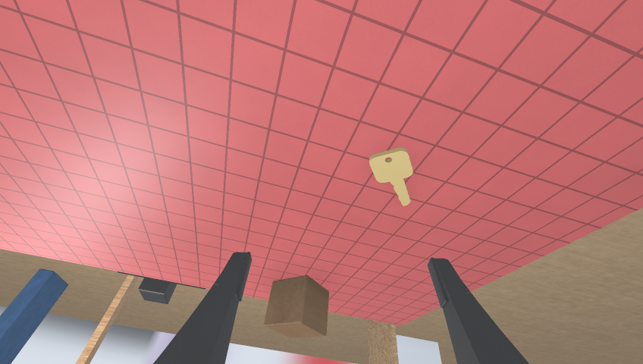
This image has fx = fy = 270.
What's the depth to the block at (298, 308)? 25.9 centimetres
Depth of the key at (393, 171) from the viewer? 15.8 centimetres
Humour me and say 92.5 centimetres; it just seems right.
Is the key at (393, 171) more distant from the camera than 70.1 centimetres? no
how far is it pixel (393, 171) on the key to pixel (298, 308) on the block 17.6 centimetres
